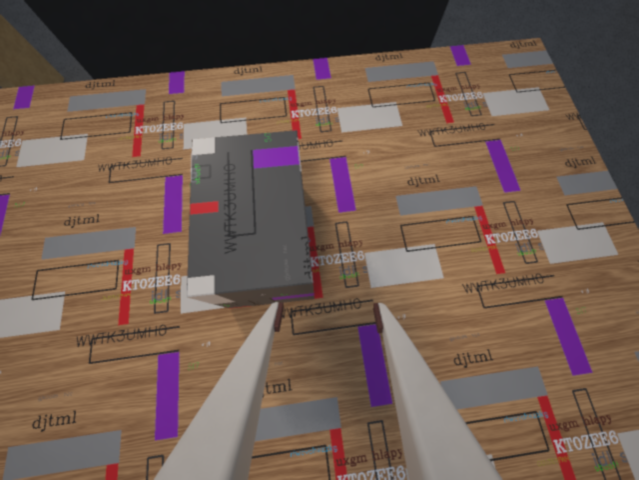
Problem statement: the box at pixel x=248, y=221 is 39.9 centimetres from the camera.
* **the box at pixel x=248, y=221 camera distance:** 39.9 centimetres
